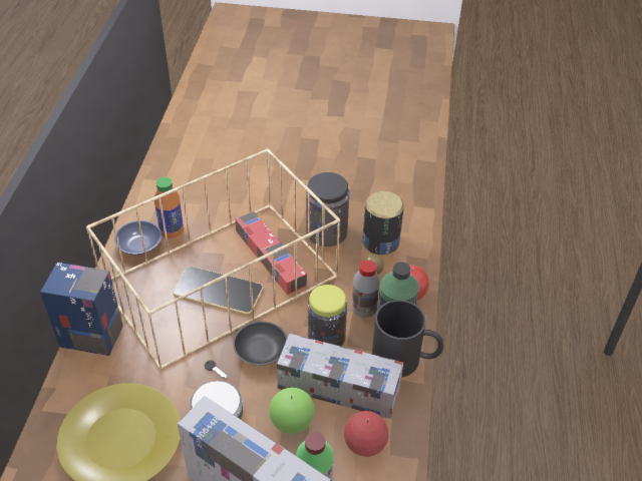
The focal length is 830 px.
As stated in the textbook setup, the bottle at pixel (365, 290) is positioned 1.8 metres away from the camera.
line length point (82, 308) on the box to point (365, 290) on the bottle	0.59 metres.
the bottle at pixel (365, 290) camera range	1.8 metres.
